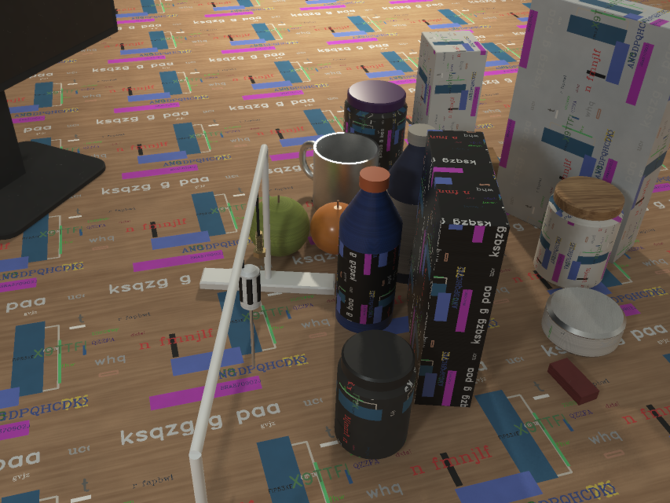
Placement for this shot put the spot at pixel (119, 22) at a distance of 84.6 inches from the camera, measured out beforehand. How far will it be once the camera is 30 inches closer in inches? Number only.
54.6
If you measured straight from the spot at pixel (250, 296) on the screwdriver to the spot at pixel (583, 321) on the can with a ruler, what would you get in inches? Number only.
20.3
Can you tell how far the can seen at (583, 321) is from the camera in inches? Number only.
41.5
